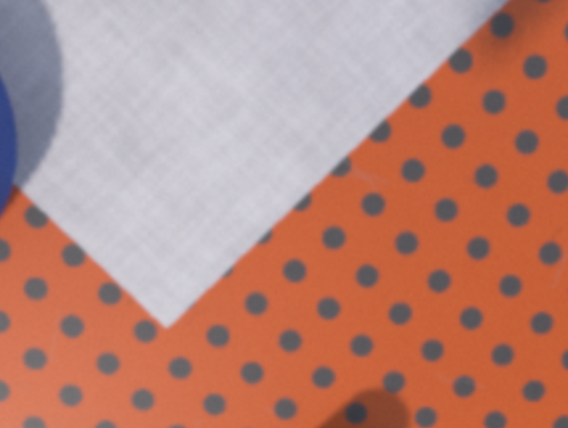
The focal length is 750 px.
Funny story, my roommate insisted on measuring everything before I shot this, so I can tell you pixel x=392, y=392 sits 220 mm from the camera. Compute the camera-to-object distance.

220 mm

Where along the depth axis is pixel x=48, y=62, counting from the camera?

213 mm

